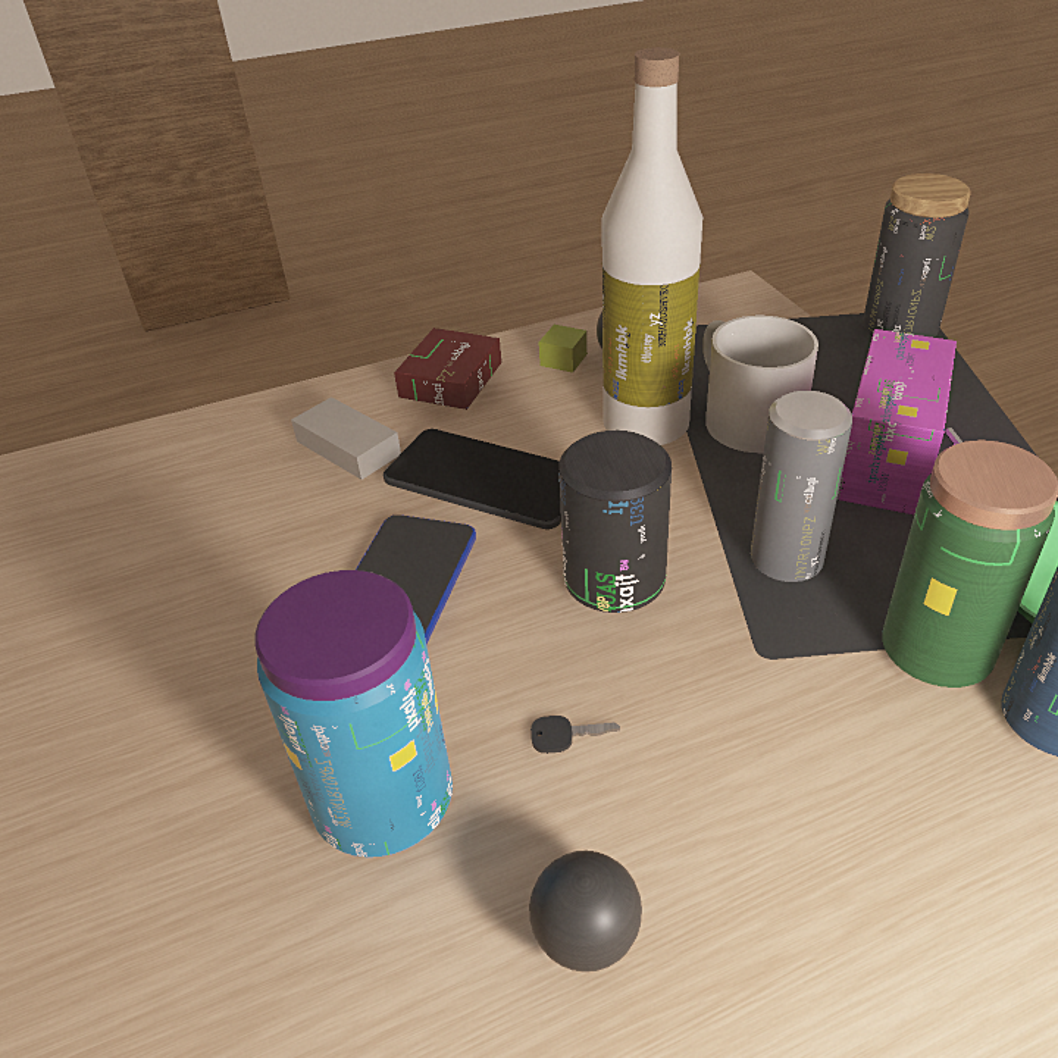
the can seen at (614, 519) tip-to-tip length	12 cm
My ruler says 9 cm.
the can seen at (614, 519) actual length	9 cm
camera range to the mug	55 cm
